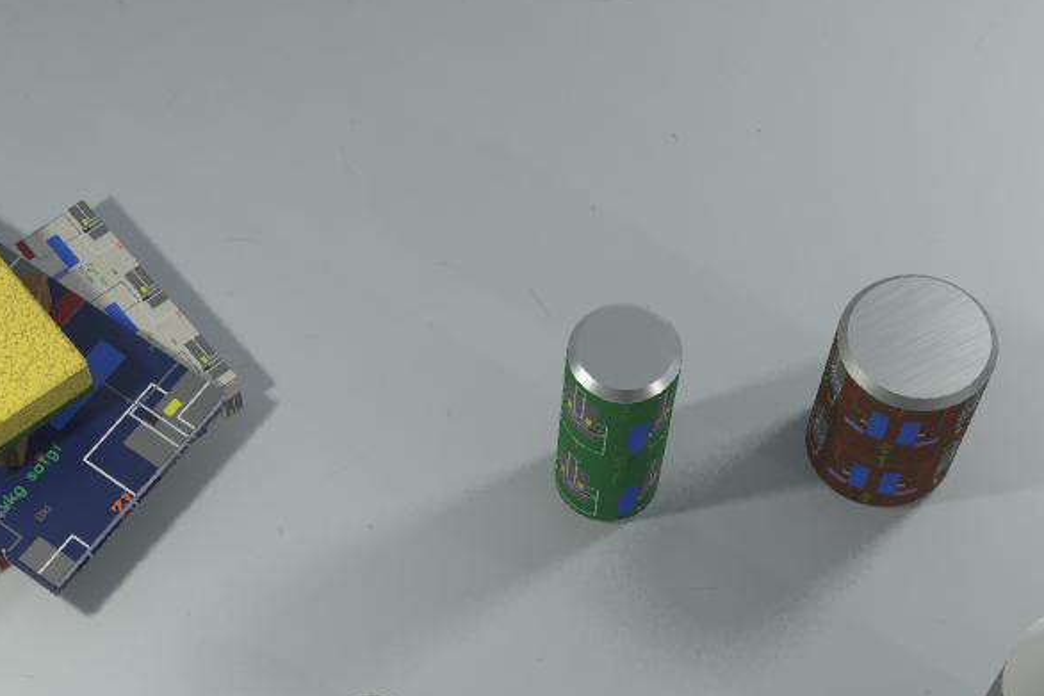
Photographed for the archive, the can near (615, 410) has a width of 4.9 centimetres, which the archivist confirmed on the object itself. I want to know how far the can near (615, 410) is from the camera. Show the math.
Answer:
Actual size = 4.9 cm (your figure)
Edges: (562, 406), (670, 418)
Size in the image = √((670 − 562)² + (418 − 406)²) = 109 px
Focal length ≈ 2200 px
Distance = focal length × actual size ÷ size in the image = 2200 × 4.9 ÷ 109 = 98.9 cm
